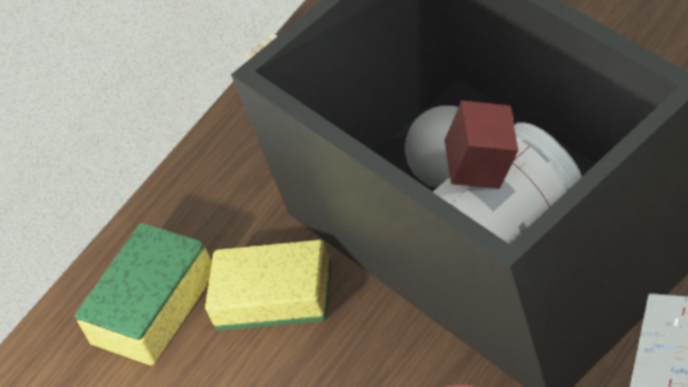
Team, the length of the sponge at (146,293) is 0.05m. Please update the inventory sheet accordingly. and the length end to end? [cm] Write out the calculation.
Physical span ≈ 5.0 cm, as given
So the length is 5.0 cm.
